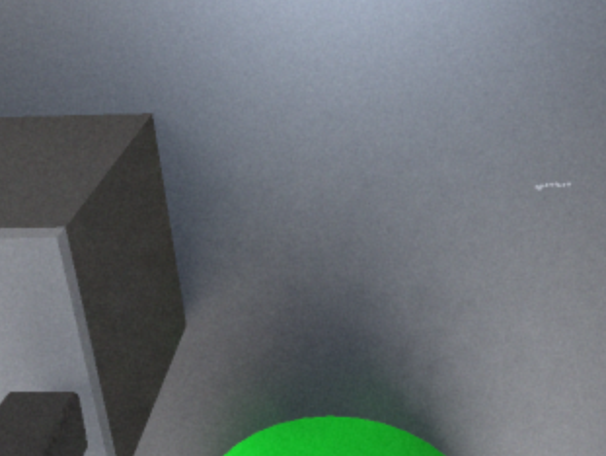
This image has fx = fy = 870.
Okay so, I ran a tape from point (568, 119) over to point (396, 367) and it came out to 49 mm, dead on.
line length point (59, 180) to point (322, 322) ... 51 mm
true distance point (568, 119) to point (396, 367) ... 49 mm
